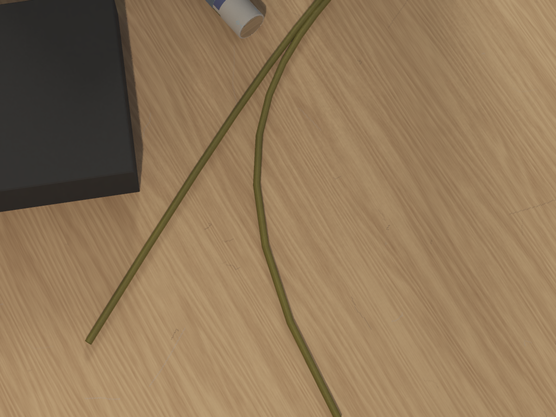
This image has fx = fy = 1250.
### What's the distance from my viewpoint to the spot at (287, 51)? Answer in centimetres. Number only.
80.3

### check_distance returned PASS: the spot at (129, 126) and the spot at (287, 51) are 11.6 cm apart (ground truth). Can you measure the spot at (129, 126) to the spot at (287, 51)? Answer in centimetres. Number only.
11.6

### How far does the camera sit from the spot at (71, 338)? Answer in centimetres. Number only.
74.1

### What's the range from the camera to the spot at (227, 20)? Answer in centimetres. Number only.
80.1

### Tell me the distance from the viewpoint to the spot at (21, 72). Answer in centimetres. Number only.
76.7

